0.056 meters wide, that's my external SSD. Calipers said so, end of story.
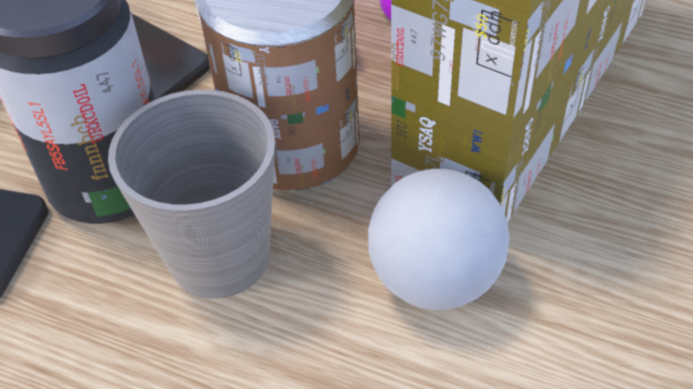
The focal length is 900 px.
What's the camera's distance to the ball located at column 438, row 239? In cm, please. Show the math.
True size ~ 6.4 cm
Opposite edges: (368, 239), (508, 239)
Apparent size = 508 - 368 = 140 px
Depth = focal length * true size / apparent size = 900 * 6.4 / 140 = 41.1 cm
